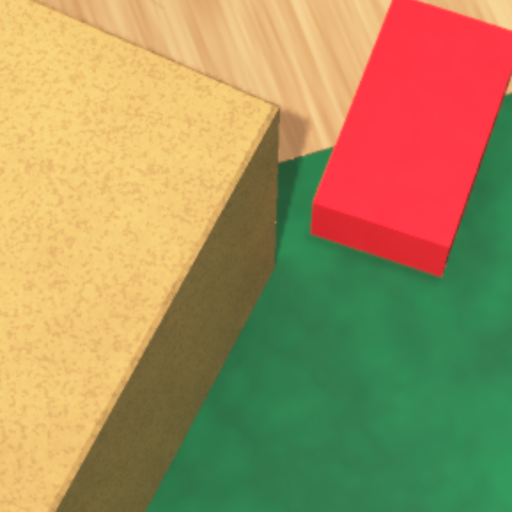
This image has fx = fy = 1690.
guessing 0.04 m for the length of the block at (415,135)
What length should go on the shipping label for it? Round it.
0.05 m
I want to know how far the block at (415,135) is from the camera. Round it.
0.31 m
